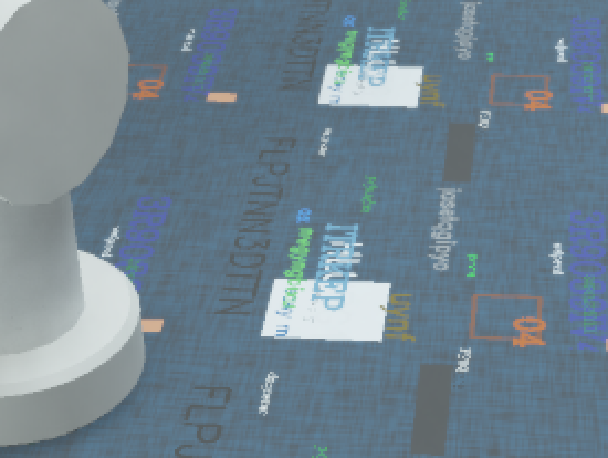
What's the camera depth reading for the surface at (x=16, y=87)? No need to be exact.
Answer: 0.71 m
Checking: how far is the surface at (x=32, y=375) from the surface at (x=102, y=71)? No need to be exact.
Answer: 0.14 m
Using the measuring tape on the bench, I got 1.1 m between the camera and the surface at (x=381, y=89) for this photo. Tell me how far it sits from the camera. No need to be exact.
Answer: 1.1 m
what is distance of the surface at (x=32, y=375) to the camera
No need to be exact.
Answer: 0.81 m
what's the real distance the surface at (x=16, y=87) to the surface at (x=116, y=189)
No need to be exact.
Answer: 0.28 m
